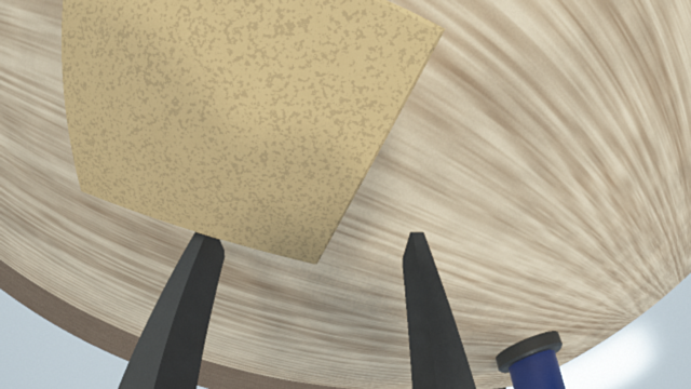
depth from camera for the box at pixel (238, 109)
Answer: 0.049 metres
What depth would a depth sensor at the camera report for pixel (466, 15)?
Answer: 0.083 metres
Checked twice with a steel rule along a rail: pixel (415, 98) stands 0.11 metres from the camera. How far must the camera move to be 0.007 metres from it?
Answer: 0.103 metres
